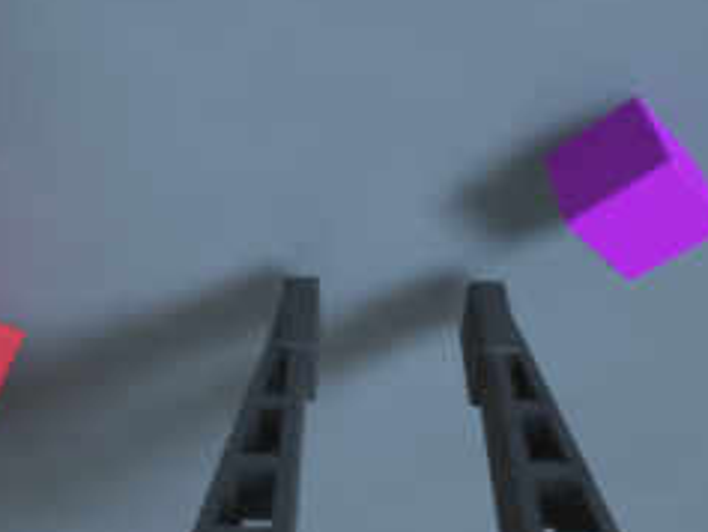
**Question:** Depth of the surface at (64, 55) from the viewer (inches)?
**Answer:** Around 4.5 inches.

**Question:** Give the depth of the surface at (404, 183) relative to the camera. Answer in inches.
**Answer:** Its depth is about 5.2 inches.

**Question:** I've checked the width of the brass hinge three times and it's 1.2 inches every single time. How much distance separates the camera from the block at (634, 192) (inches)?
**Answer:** The depth is 4.2 inches.

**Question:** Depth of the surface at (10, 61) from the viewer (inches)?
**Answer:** The depth is 4.5 inches.

